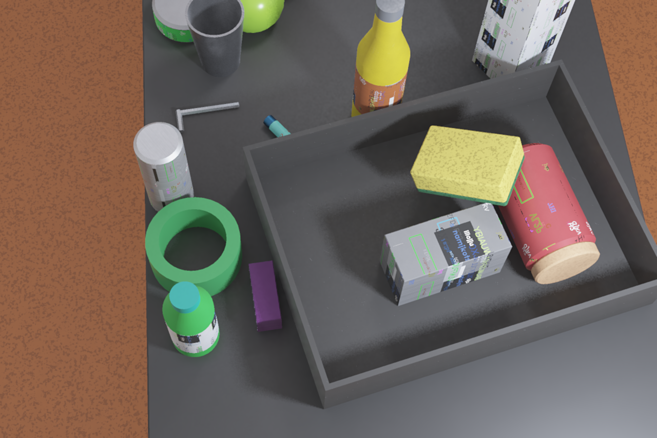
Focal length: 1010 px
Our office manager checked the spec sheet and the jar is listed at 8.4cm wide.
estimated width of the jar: 8.4cm.
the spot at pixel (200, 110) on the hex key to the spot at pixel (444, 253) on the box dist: 37.3cm.
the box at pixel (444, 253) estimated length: 14.6cm.
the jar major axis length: 13.8cm.
